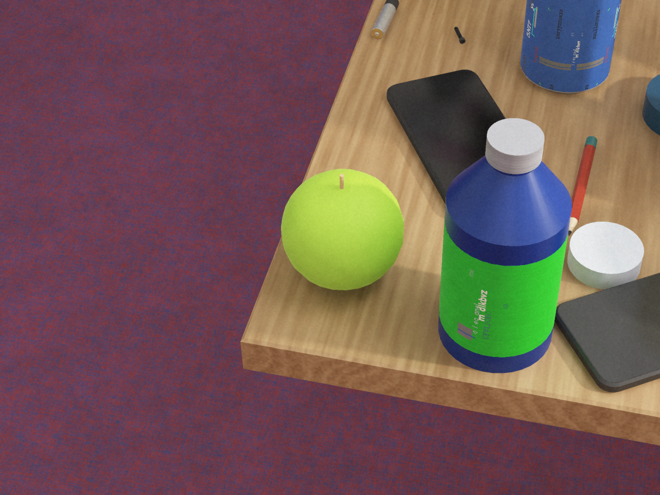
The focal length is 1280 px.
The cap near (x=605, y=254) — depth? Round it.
80 cm or so.
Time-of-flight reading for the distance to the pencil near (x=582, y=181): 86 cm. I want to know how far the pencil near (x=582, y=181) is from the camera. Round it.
The stated value is 86 cm.
